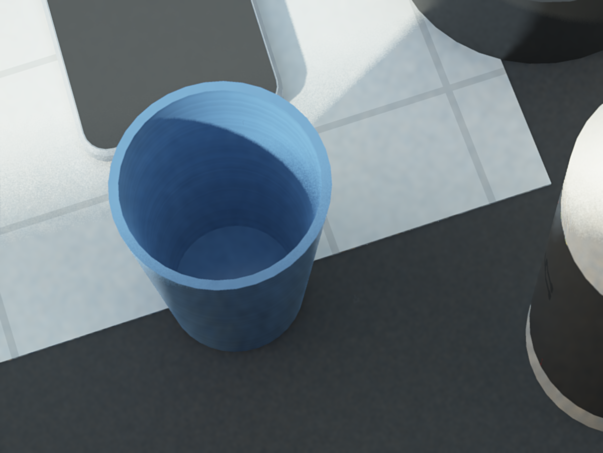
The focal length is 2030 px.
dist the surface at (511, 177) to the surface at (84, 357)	16cm
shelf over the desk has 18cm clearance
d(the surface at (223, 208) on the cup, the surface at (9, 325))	8cm
